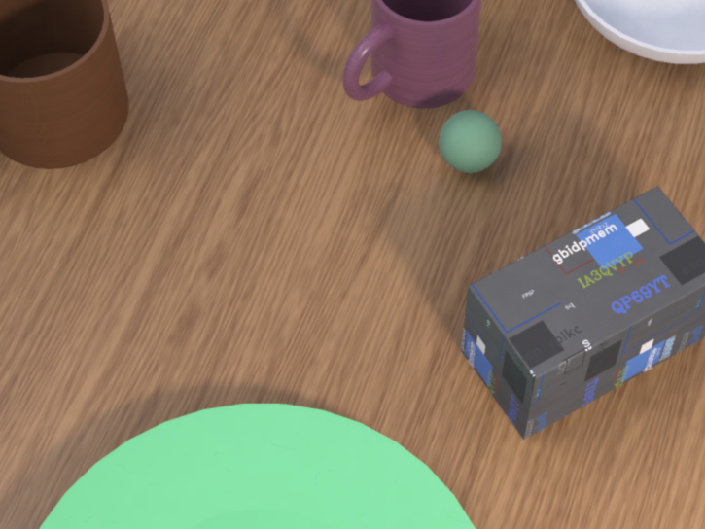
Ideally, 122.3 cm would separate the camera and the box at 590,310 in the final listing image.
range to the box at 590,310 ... 84.8 cm
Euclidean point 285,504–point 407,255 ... 17.6 cm
